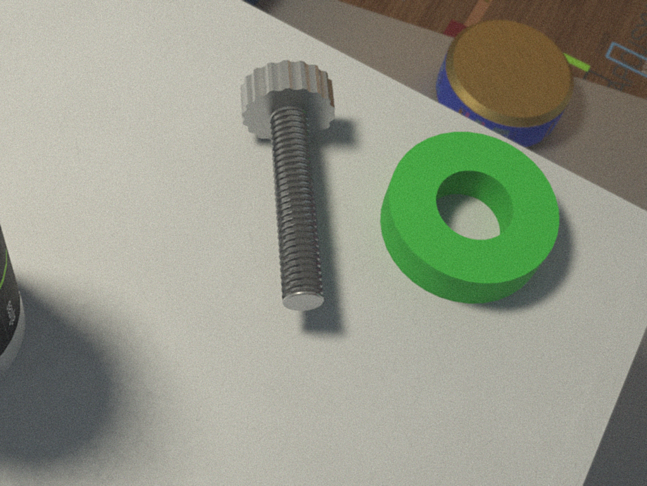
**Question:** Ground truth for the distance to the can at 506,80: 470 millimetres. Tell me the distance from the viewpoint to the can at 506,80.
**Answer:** Depth: 470 millimetres.

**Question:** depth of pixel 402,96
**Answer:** Depth: 329 millimetres.

